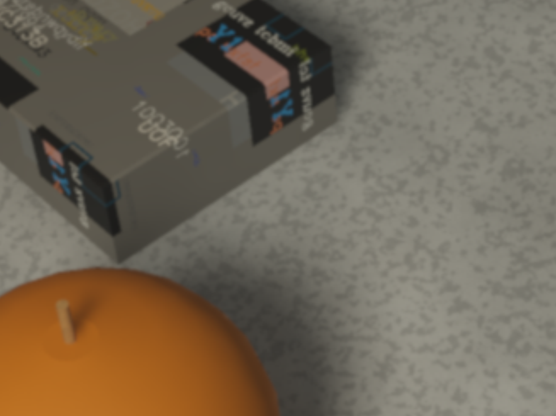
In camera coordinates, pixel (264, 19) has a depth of 49.7cm.
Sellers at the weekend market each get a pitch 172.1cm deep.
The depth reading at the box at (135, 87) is 48.1cm.
